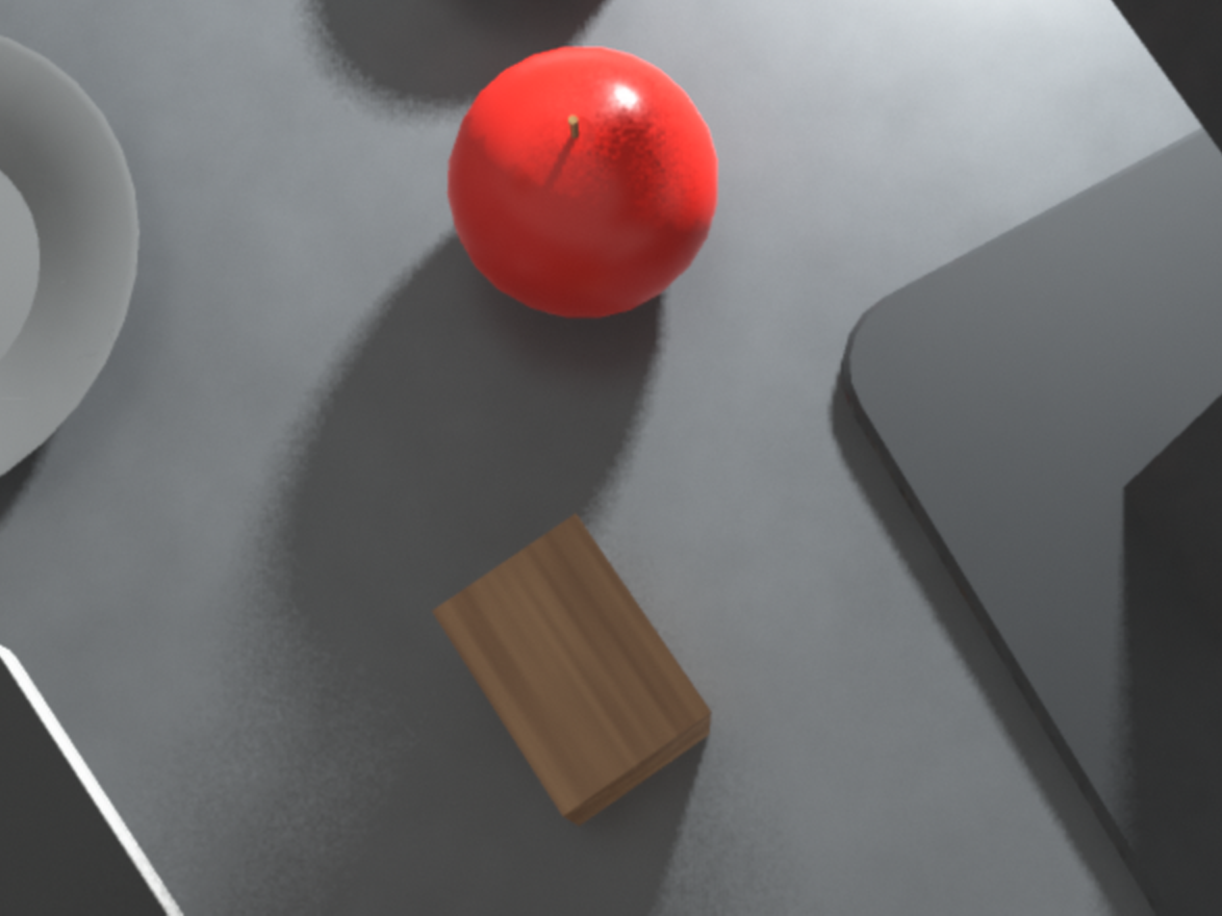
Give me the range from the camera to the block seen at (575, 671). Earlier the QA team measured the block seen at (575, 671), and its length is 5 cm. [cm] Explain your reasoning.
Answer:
Actual span ≈ 5.0 cm, as given
Endpoints: (502, 565), (646, 777)
Apparent span = sqrt((646 - 502)^2 + (777 - 565)^2) = 256 px
Focal length ≈ 1830 px
Depth = focal length * actual span / apparent span = 1830 * 5.0 / 256 = 35.7 cm
